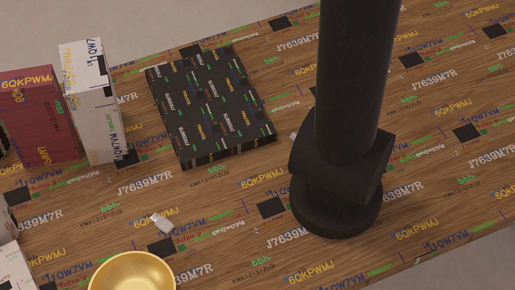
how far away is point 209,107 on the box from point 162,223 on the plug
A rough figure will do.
My estimate is 8 inches.
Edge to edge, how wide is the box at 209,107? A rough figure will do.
6 inches wide.
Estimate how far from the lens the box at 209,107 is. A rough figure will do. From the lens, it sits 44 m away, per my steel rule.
44 m can't be right. It looks like about 44 inches.
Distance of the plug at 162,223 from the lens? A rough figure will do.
Roughly 40 inches from the viewpoint.
